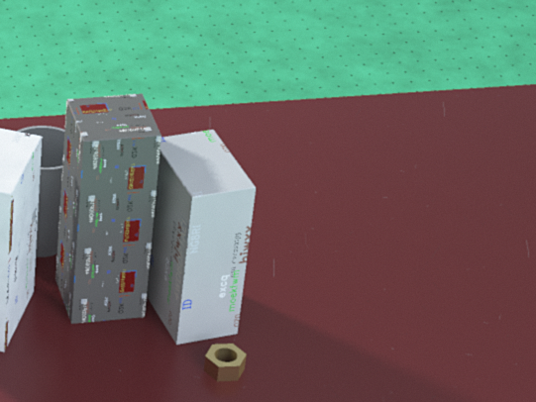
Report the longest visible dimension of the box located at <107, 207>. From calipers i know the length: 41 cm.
41 cm.
